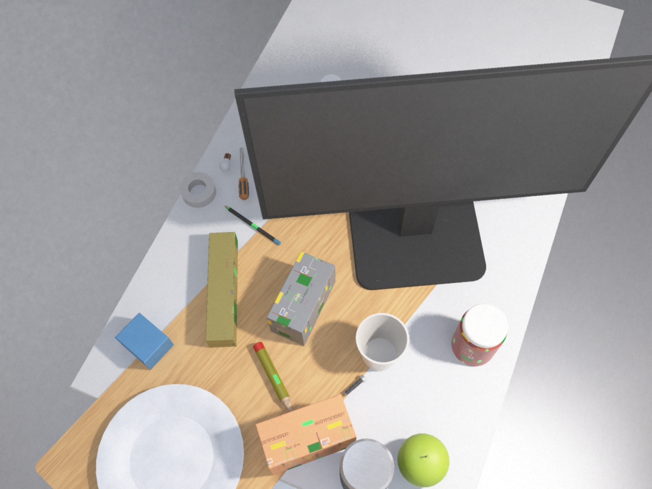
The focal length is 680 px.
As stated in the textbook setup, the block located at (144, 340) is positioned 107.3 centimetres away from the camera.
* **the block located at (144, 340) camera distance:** 107.3 centimetres
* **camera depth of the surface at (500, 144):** 91.8 centimetres
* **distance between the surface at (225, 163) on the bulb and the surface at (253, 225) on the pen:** 13.3 centimetres
